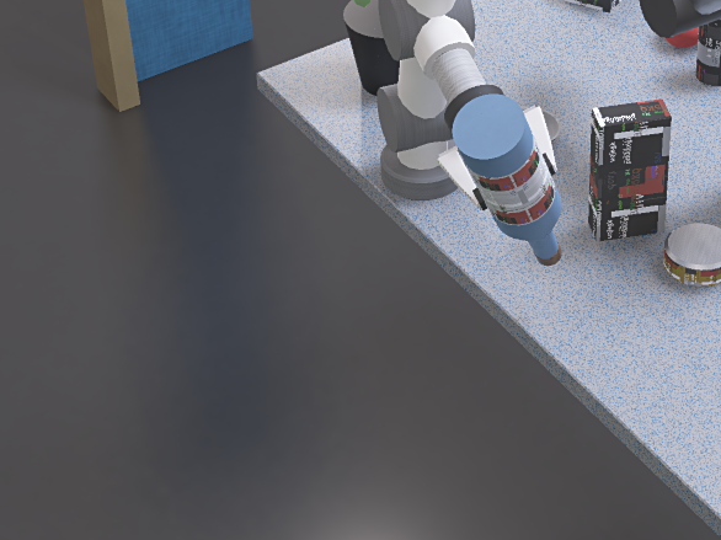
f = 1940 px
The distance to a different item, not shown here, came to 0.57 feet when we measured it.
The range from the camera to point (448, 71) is 7 feet.
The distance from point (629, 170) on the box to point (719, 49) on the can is 1 foot.
